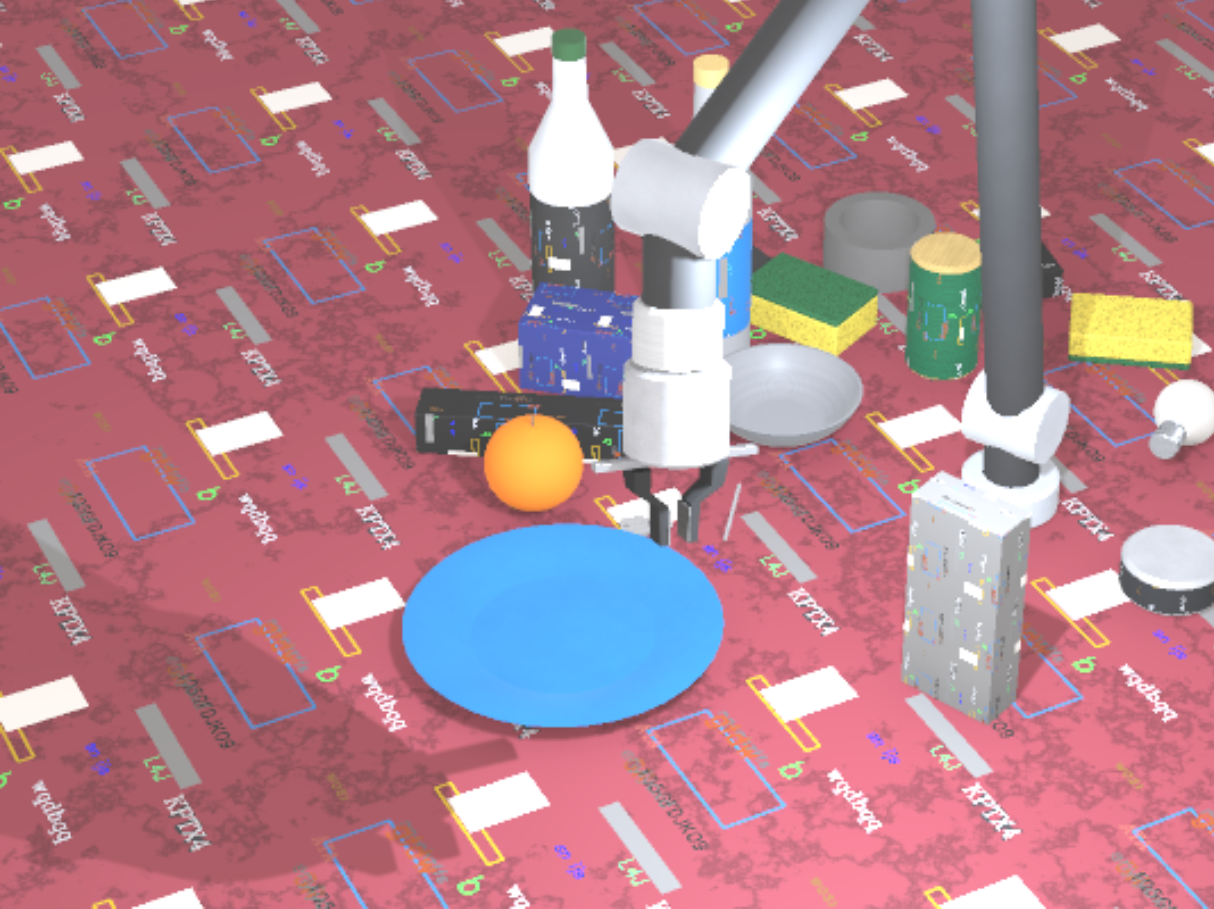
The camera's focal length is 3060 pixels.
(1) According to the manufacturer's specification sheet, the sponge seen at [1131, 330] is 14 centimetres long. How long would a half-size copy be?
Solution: 7 centimetres.
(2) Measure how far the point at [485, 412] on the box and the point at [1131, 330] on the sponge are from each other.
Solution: 77 centimetres.
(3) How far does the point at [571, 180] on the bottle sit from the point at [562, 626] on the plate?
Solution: 57 centimetres.
